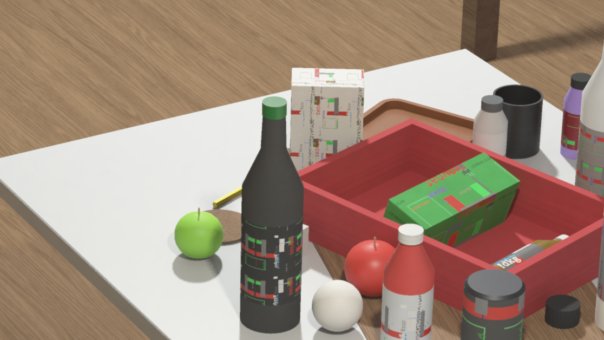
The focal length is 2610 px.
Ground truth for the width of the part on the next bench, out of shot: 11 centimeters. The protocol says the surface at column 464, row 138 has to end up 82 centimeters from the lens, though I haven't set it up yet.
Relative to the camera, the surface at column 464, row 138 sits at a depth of 373 centimeters.
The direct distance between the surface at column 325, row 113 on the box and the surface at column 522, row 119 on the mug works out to 30 centimeters.
